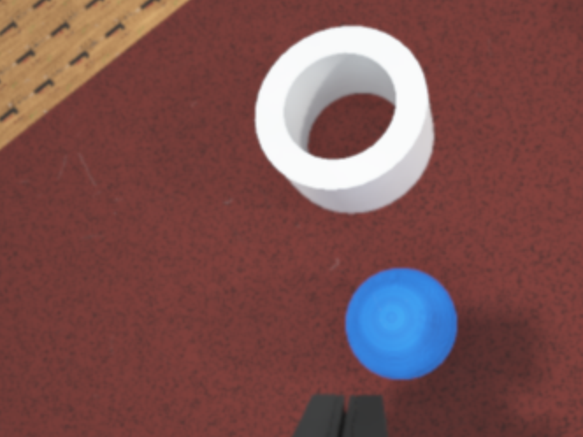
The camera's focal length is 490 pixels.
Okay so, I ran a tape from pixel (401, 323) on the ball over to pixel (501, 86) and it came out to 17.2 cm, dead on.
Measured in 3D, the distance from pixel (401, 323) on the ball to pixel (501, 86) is 17.2 cm.
